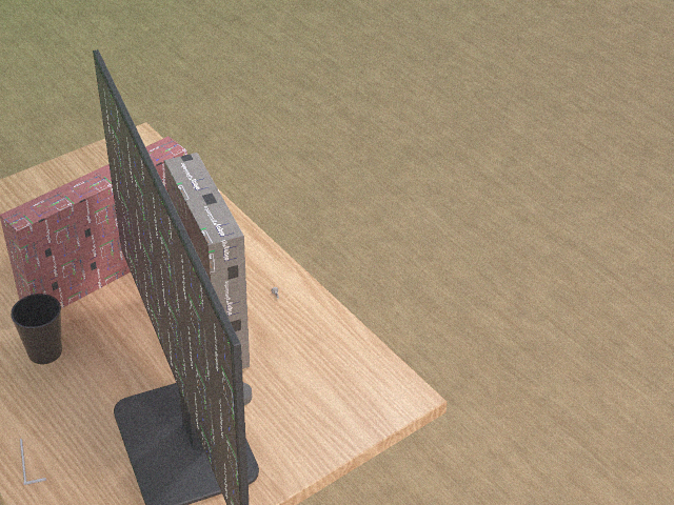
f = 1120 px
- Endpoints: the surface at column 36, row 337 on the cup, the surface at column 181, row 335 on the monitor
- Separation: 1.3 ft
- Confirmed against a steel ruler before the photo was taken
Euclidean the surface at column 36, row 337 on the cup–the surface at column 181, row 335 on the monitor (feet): 1.3
